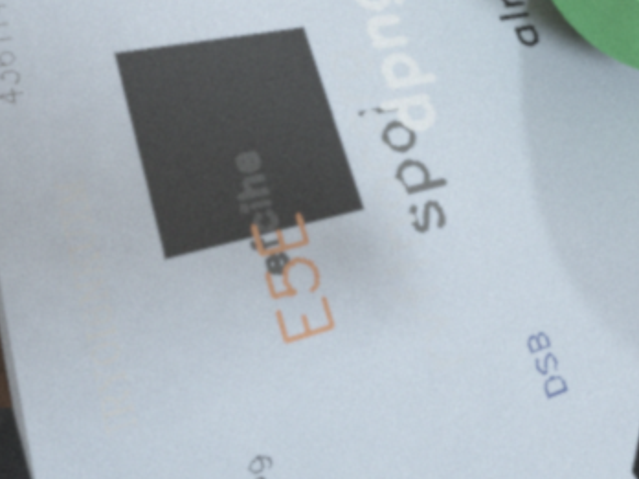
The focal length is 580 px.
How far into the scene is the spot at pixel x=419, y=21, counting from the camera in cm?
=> 16.1
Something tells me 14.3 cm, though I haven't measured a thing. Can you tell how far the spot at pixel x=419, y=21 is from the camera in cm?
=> 16.1
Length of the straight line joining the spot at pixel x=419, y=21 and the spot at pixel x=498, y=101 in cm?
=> 3.2
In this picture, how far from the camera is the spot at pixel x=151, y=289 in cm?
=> 12.8
